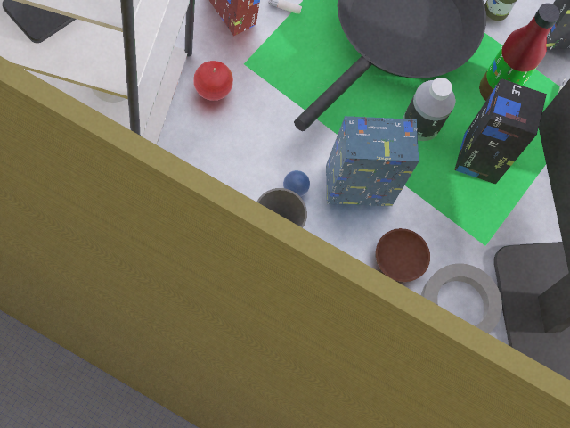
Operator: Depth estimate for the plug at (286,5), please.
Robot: 159.3 centimeters.
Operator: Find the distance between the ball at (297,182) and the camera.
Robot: 146.1 centimeters.
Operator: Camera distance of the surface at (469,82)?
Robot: 159.6 centimeters.
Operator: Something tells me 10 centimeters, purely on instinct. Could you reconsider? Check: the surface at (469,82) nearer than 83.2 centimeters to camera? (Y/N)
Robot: N.
